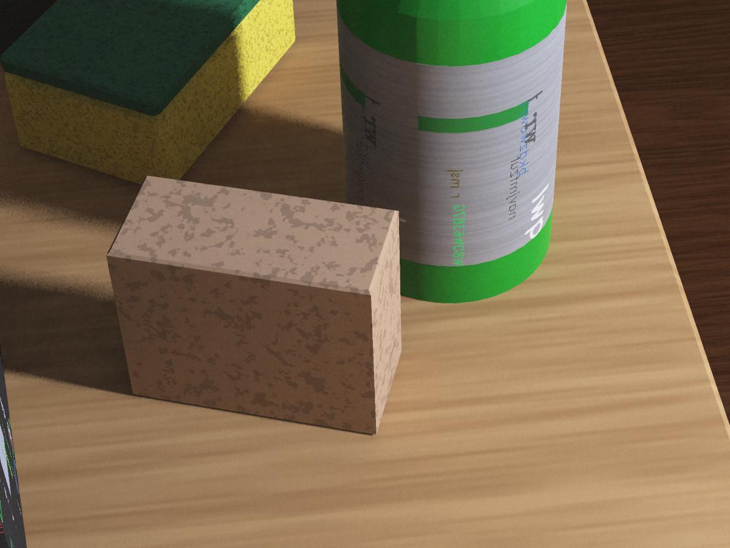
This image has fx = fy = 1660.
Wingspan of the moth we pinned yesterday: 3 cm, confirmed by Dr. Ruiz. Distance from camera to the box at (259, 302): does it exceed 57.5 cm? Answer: No.
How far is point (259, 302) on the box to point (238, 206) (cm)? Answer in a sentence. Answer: Point (259, 302) on the box and point (238, 206) are 2.8 cm apart.
